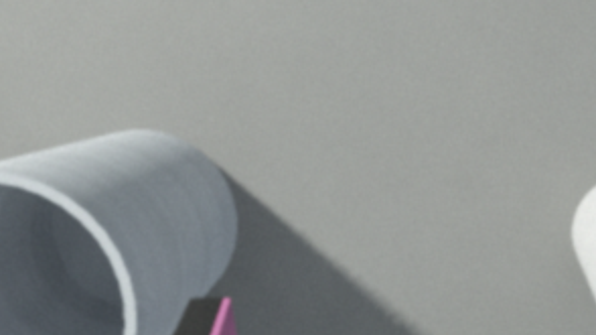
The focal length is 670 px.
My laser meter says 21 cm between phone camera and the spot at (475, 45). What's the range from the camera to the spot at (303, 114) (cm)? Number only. 22.3
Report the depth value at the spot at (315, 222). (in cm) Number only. 22.8
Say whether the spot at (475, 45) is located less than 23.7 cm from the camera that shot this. yes
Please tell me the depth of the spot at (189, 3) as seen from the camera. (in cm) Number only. 22.4
